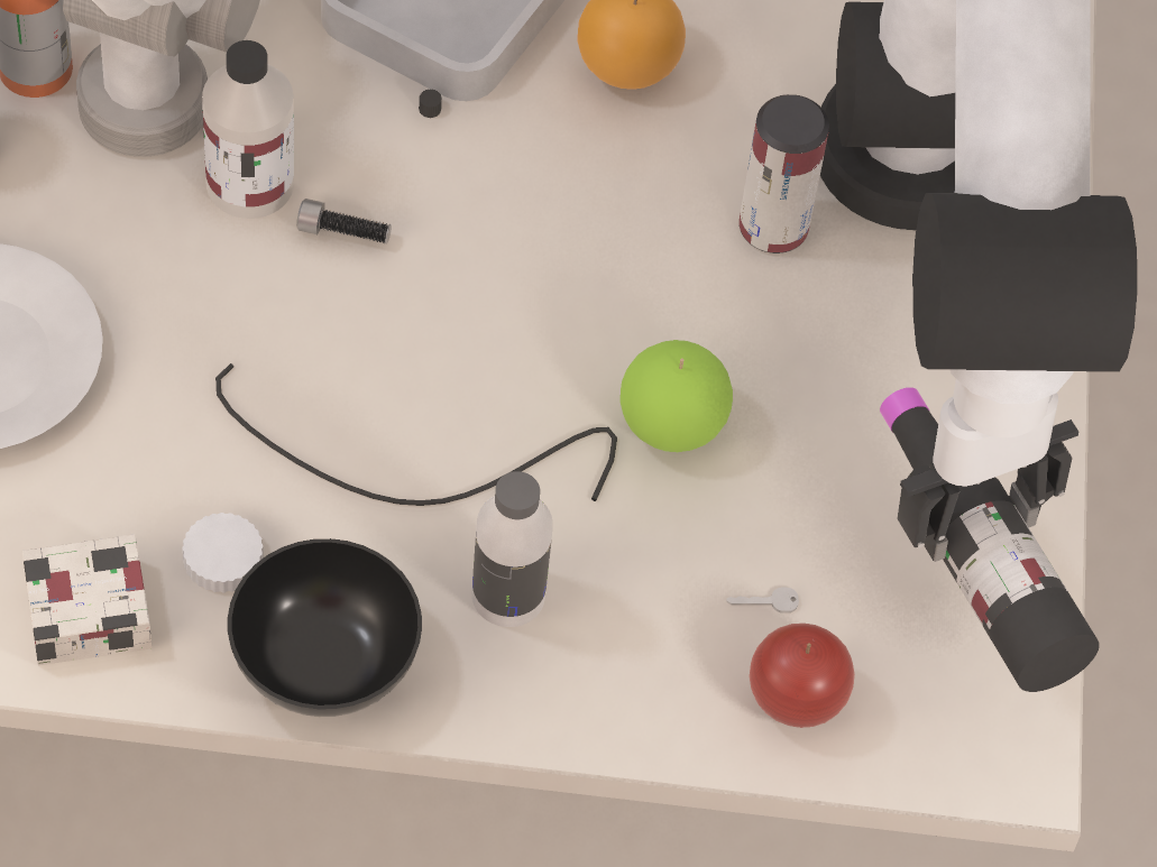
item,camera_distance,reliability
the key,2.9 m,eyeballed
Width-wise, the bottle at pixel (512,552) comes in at 0.05 m.
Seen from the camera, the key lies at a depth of 2.49 m.
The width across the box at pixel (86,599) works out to 0.08 m.
